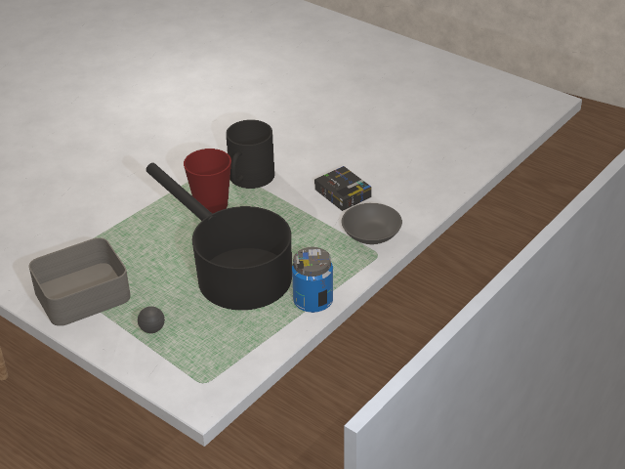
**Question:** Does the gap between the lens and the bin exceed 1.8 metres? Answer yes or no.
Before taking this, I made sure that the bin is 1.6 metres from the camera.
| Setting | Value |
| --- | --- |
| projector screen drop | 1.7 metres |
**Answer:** No.

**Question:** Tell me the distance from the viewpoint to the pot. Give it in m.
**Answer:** About 1.6 metres.

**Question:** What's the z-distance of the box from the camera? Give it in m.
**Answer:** About 1.7 metres.

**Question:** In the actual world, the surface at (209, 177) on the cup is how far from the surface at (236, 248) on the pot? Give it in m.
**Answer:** About 0.1 metres.

